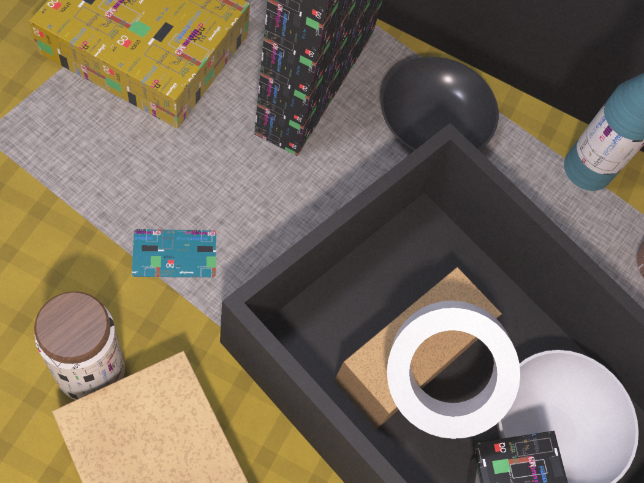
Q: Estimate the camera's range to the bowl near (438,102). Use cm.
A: 103.8 cm, roughly.
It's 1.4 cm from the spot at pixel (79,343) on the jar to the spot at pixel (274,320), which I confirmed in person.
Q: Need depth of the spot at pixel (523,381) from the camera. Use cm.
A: 88.5 cm, roughly.
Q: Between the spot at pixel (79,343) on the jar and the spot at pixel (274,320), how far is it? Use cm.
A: 1.4 cm can't be right. It looks like about 23 cm.
